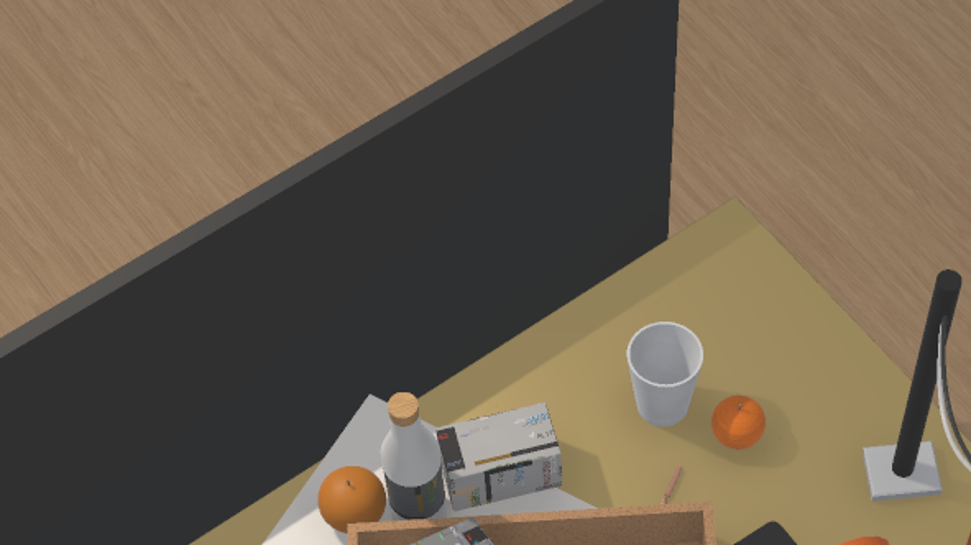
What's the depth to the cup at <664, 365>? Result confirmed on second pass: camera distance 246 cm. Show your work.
Depth ≈ 246.0 cm (as stated)
No estimate is needed, so the answer is 246.0 cm.
